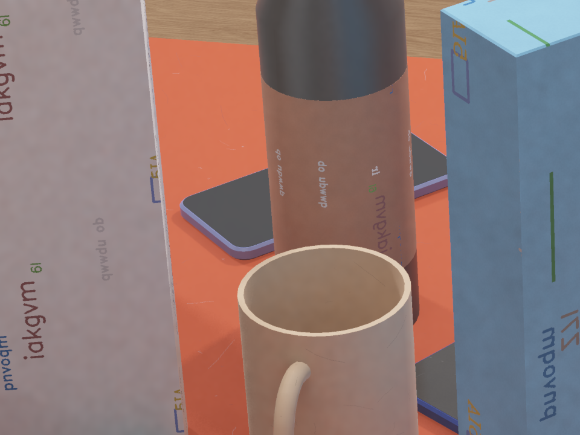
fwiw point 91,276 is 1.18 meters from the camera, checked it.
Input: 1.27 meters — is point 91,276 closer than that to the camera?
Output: Yes.
